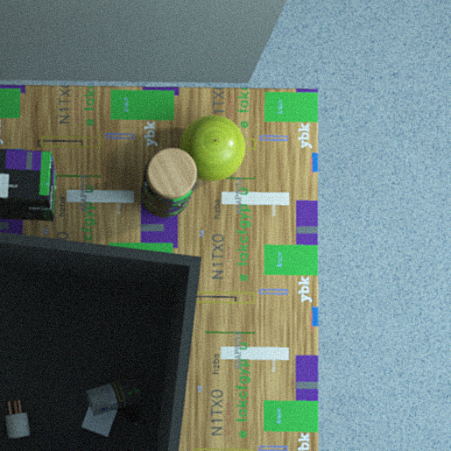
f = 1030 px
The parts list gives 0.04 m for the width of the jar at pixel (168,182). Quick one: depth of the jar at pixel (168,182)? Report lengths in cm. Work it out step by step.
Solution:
Physical span = 4.0 cm, as given
Opposite edges: (144, 174), (193, 191)
Apparent span = sqrt((193 - 144)**2 + (191 - 174)**2) = 52 px
Depth = focal length * physical span / apparent span = 1030 * 4.0 / 52 = 79.2 cm
